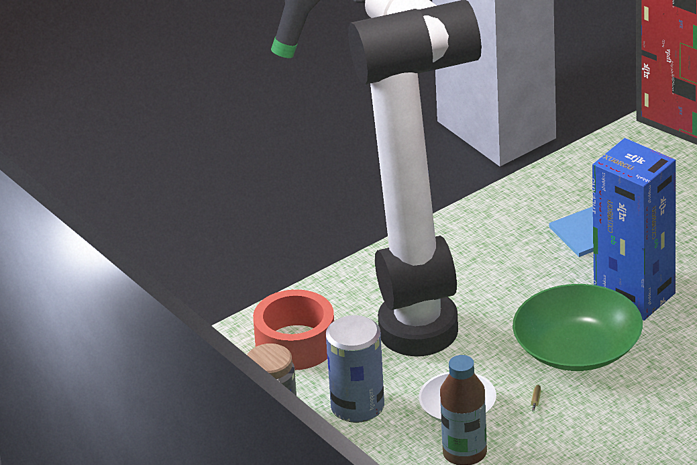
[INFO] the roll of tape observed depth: 16.2 feet
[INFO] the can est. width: 0.2 feet
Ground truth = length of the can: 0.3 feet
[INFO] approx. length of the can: 0.3 feet
